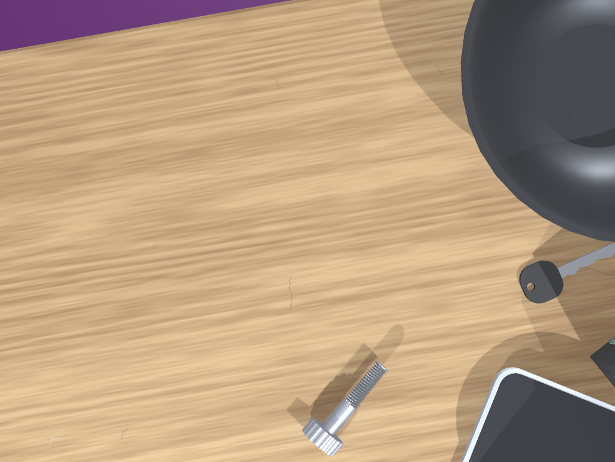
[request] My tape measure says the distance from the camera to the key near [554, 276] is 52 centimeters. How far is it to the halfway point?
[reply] 26 centimeters
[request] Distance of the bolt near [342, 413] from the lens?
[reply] 50.8 centimeters
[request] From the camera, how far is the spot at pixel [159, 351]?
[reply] 51.9 centimeters
